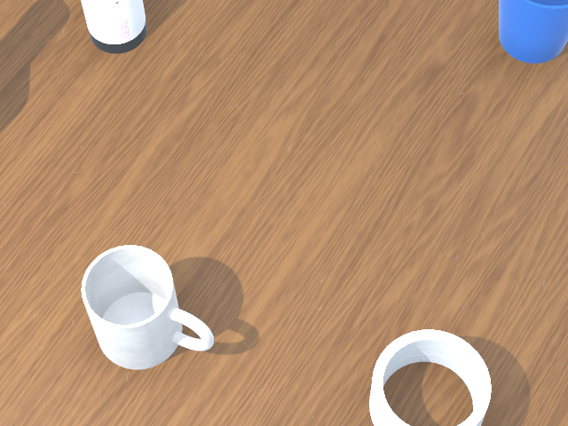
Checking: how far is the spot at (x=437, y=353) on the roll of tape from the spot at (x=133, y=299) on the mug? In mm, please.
Approximately 259 mm.
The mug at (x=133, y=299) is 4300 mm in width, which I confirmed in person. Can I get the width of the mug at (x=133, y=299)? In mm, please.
Roughly 70 mm. The 4300 mm figure must have the wrong number or unit.
